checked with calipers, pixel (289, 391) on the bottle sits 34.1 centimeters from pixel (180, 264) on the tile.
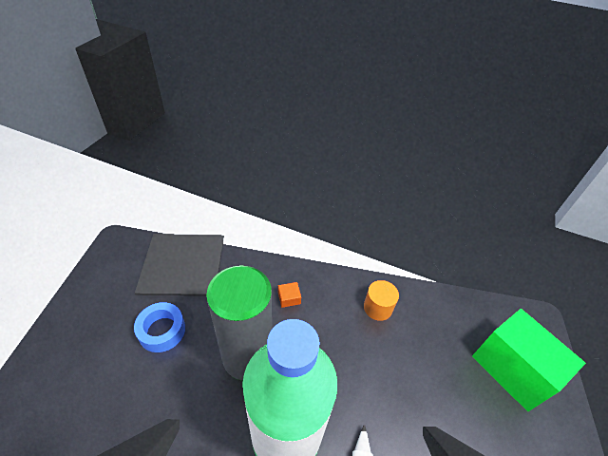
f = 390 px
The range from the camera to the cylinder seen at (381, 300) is 49.6 centimeters.
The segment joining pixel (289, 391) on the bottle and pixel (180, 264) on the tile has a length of 34.1 centimeters.
